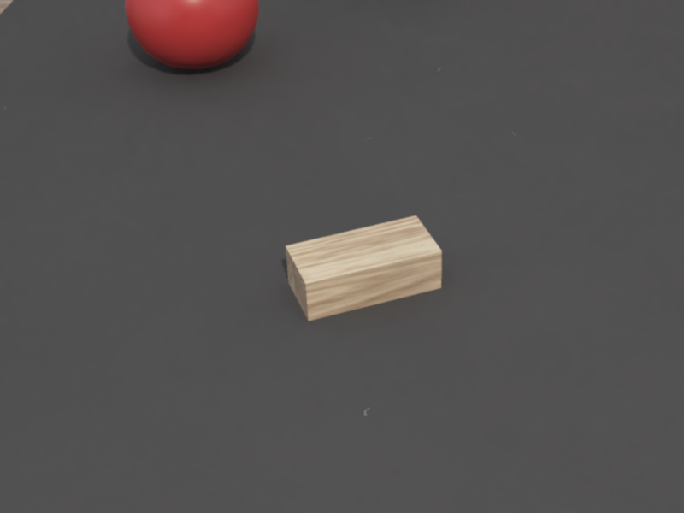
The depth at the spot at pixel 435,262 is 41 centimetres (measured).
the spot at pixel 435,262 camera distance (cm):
41
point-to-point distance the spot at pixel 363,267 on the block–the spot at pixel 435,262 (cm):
2.7
